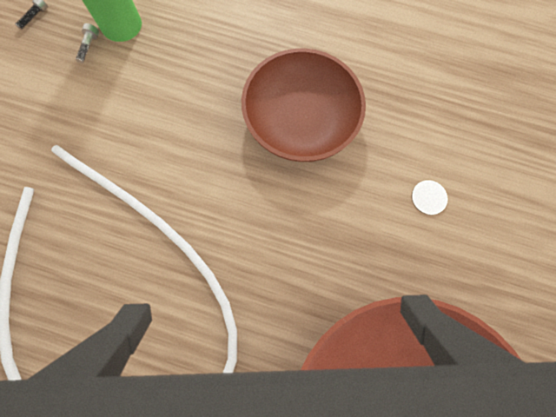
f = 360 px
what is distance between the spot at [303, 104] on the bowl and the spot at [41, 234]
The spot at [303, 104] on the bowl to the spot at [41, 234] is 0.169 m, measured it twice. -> 0.169 m
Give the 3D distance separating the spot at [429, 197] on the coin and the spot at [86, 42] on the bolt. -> 0.23 m
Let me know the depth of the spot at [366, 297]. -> 0.195 m
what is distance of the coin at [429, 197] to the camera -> 0.208 m
